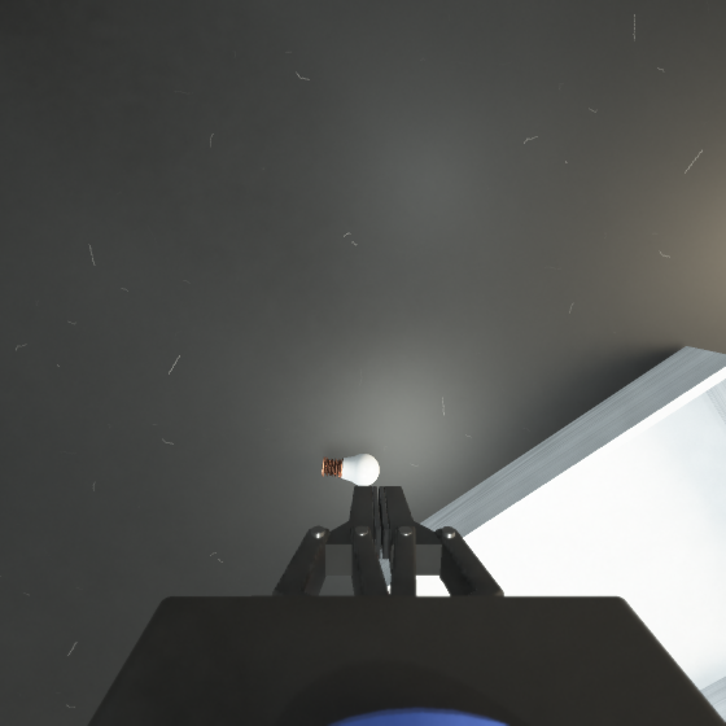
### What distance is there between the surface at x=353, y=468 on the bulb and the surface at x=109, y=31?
About 26.3 centimetres

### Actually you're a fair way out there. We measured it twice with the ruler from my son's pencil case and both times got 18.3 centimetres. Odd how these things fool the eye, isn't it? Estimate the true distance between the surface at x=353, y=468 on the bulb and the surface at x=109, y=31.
18.3 centimetres

